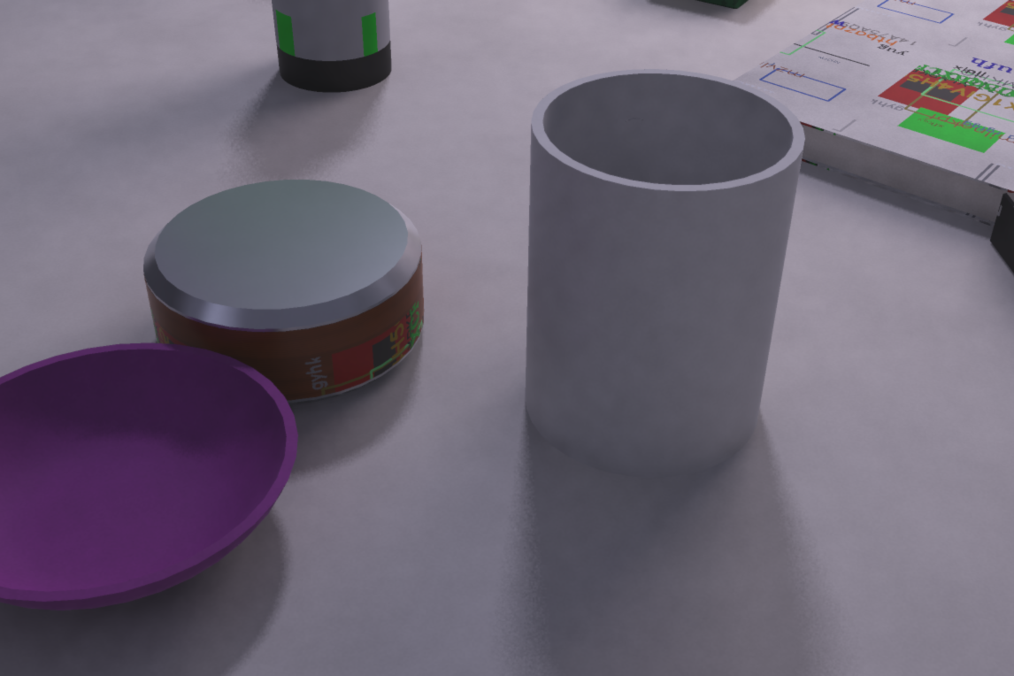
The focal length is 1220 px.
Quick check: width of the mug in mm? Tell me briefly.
Approximately 68 millimetres.
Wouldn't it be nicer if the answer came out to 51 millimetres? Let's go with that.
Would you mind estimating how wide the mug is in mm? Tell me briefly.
Probably around 68 millimetres.
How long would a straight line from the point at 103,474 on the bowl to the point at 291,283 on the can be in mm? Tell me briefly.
Looks like 75 millimetres.
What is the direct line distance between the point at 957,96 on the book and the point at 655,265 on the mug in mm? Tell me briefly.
277 millimetres
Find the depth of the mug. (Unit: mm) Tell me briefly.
Its depth is about 304 millimetres.
